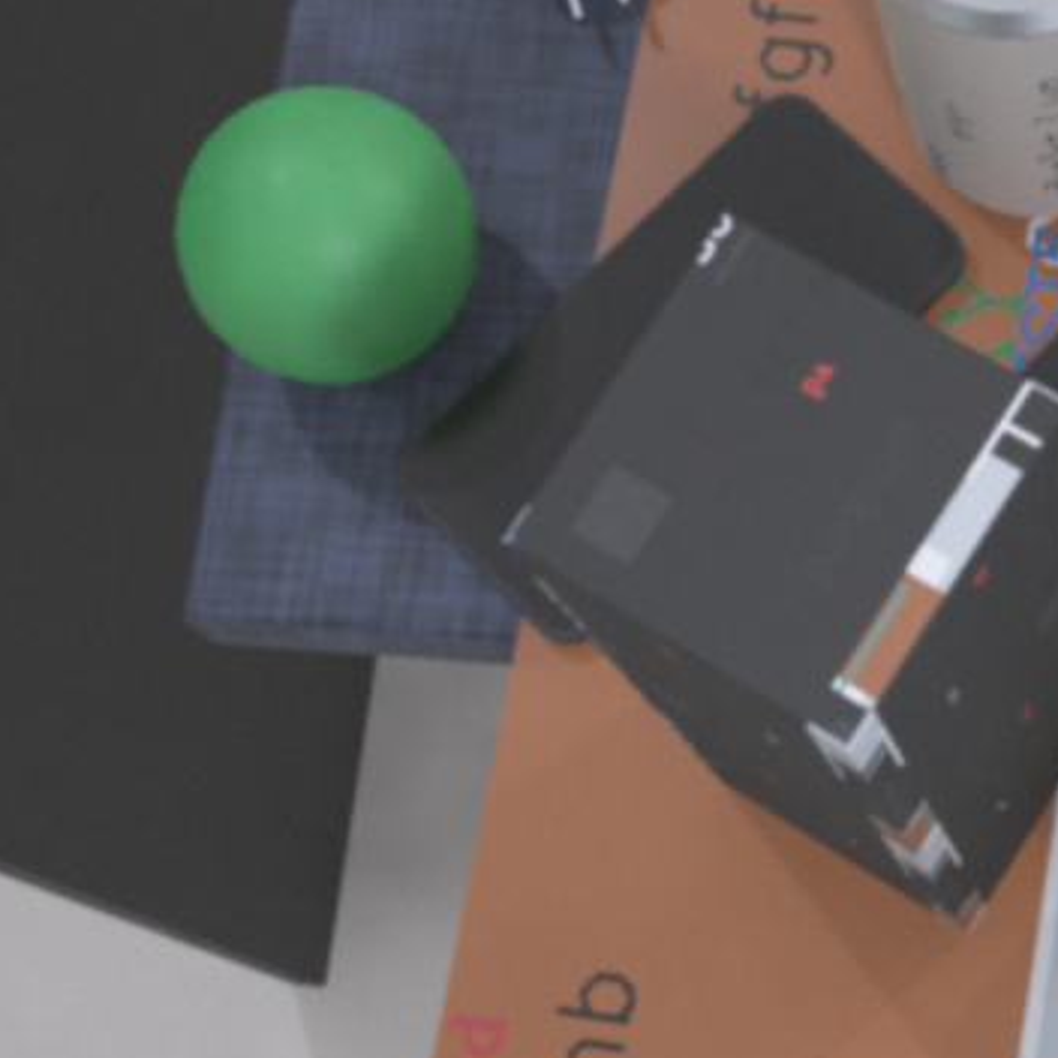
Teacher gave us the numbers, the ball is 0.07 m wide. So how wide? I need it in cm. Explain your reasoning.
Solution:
Actual span ≈ 7.0 cm (from the question)
No estimate is needed, so the answer is 7.0 cm.
